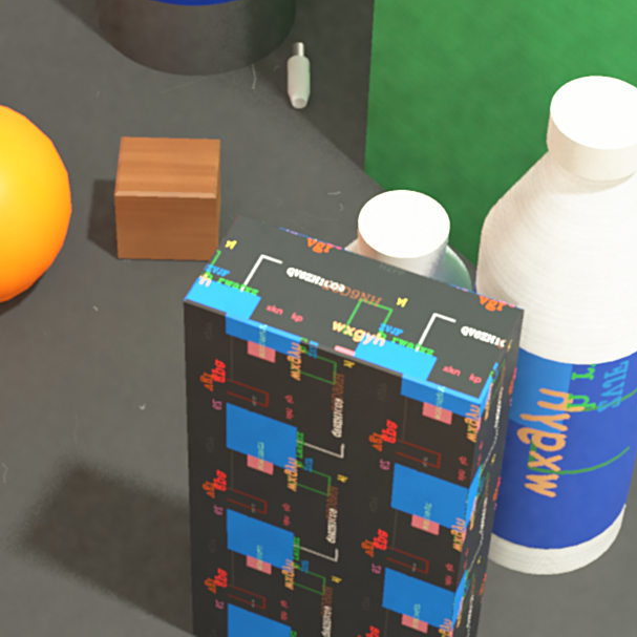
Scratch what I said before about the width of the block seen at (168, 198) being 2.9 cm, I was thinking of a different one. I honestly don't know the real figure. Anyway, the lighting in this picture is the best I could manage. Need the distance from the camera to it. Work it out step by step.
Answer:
Actual size ≈ 4.0 cm
Endpoints: (114, 197), (219, 199)
Size in pixels = √((219 - 114)² + (199 - 197)²) = 105 px
Focal length ≈ 2050 px
Depth = focal length × actual size / size in pixels = 2050 × 4.0 / 105 = 78.1 cm
